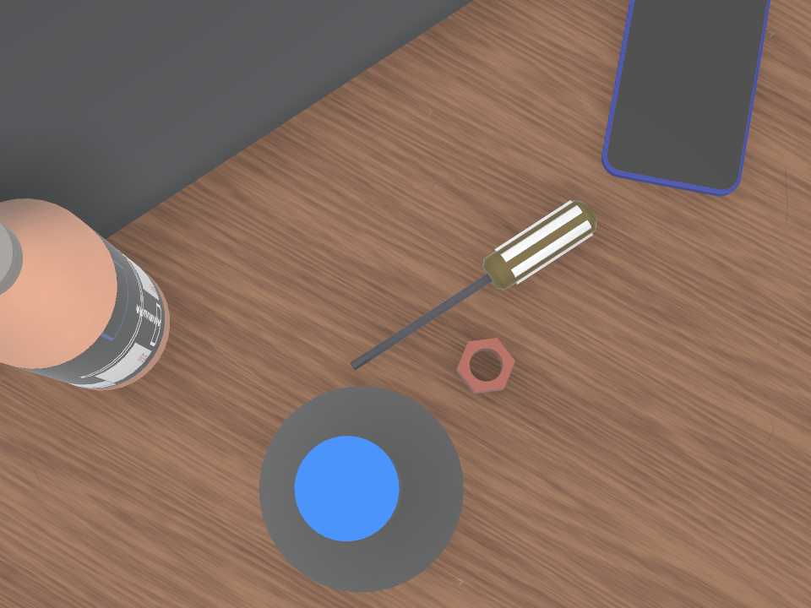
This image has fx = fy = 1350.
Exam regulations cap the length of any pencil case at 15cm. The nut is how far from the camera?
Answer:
68.1cm
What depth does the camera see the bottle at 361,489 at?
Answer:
38.7cm
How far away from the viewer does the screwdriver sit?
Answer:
68.1cm
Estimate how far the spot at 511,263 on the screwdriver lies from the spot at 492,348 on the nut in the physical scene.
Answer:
4.4cm
